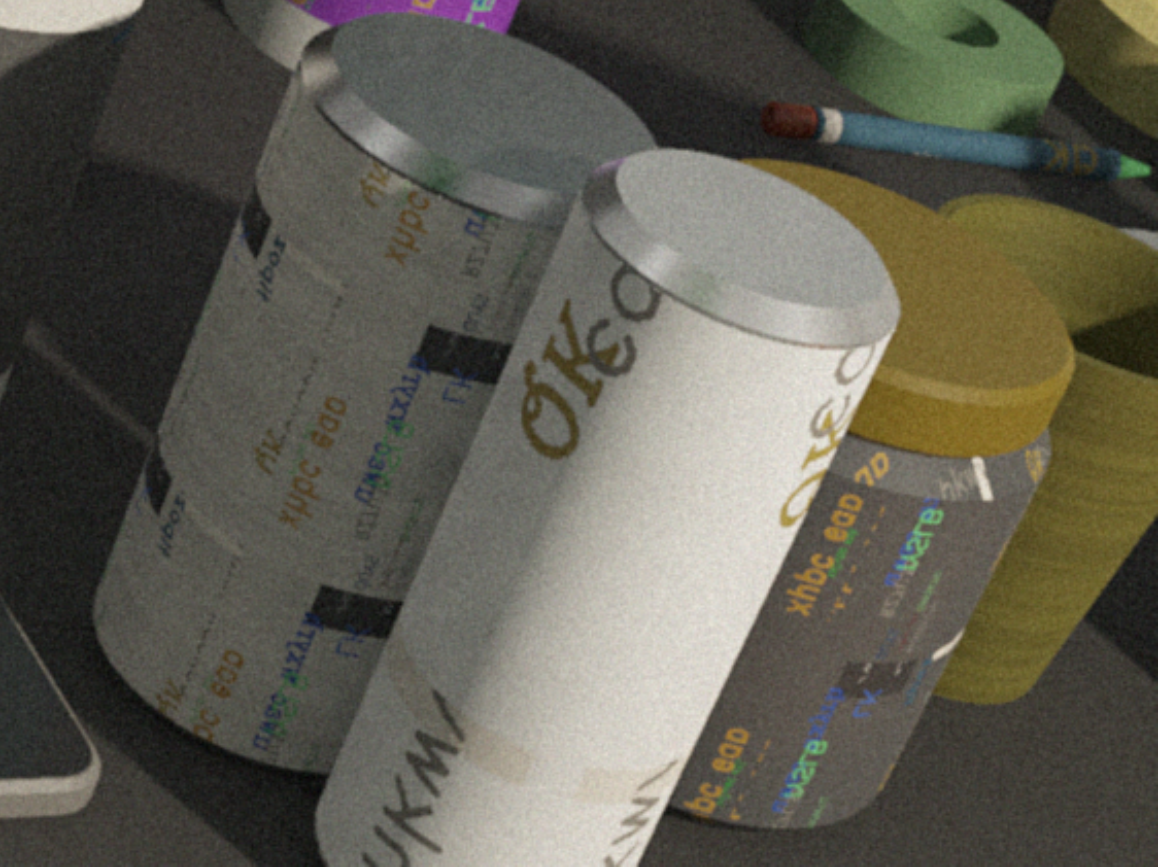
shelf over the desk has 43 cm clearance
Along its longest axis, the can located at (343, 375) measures 13.3 cm.
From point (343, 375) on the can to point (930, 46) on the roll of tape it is 44.2 cm.
